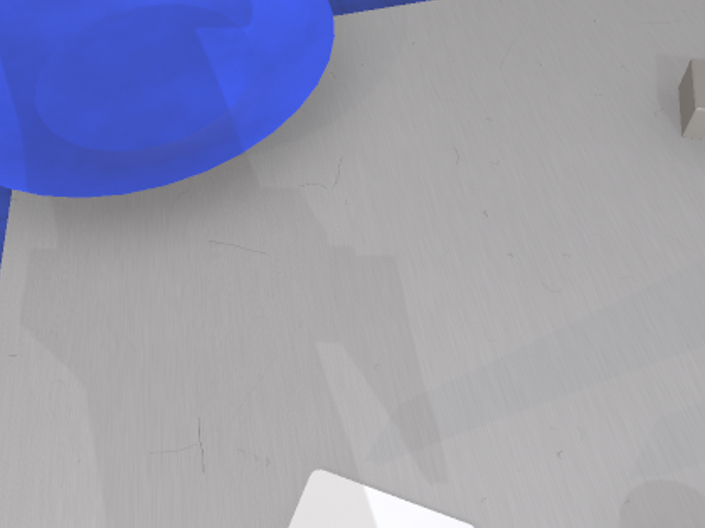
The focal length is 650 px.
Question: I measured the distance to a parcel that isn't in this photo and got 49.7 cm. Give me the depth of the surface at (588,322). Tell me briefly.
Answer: About 22.8 cm from the camera.

